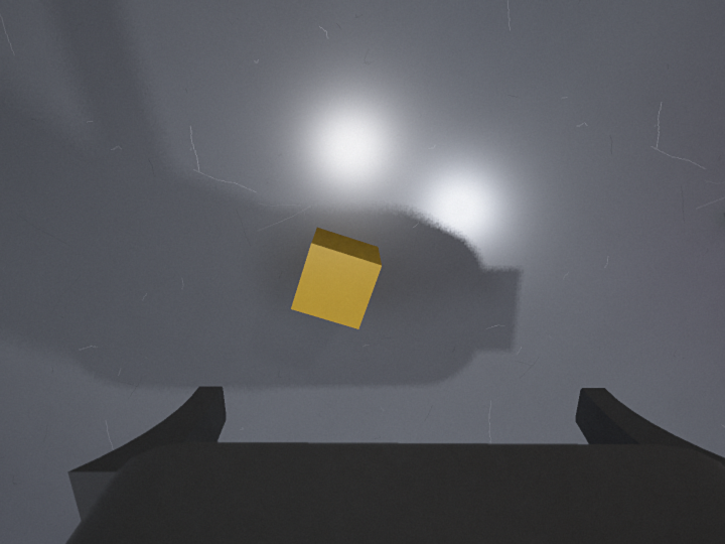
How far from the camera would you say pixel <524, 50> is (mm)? 153 mm.
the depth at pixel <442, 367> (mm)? 189 mm.
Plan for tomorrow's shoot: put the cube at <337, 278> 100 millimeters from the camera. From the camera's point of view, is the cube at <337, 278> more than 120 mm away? Yes.
